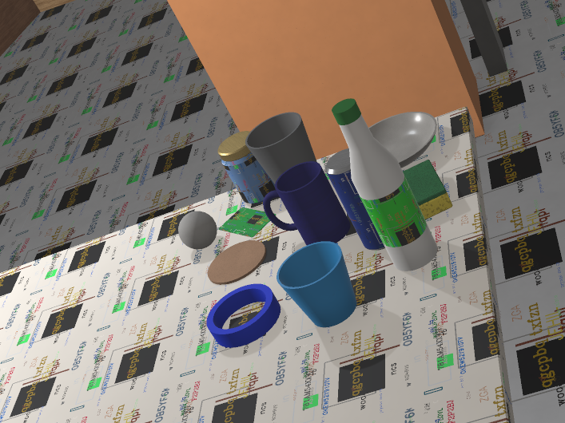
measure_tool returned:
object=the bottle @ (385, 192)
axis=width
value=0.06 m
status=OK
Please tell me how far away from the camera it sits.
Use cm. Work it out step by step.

Physical span ≈ 6.0 cm (your figure)
Endpoints: (359, 195), (402, 173)
Apparent span = √((402 - 359)² + (195 - 173)²) = 48 px
Focal length ≈ 1070 px
Distance = focal length · physical span / apparent span = 1070 · 6.0 / 48 = 133.8 cm
